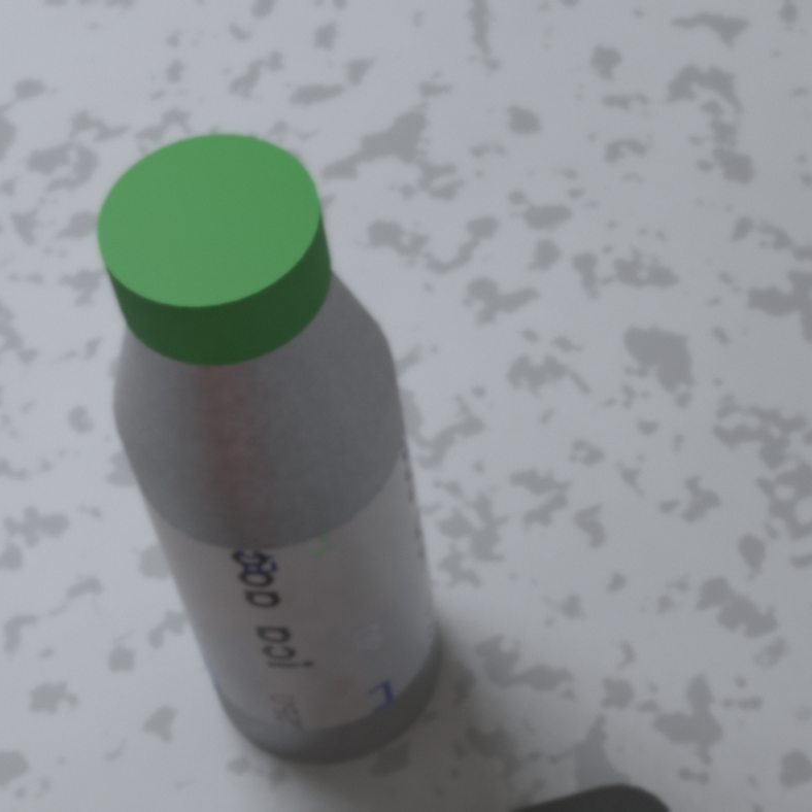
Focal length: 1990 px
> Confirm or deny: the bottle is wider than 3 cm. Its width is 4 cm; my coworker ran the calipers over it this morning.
Yes.
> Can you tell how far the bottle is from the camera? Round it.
27 cm.
